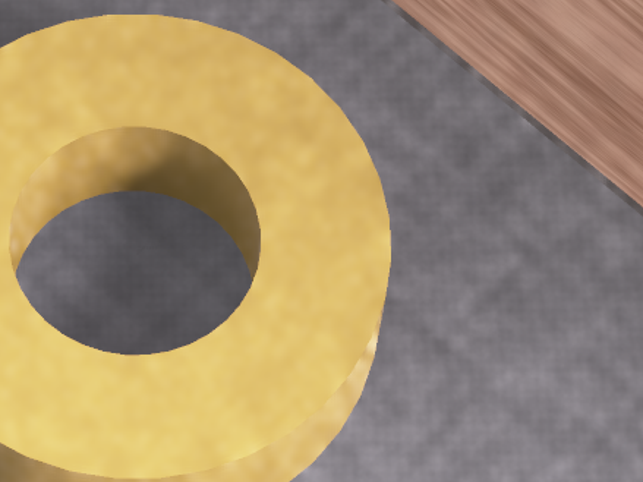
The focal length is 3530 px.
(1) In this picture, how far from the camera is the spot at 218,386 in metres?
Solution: 0.439 m
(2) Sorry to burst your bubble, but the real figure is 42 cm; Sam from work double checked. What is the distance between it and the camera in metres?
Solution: 0.42 m
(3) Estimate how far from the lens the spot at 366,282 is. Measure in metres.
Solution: 0.427 m
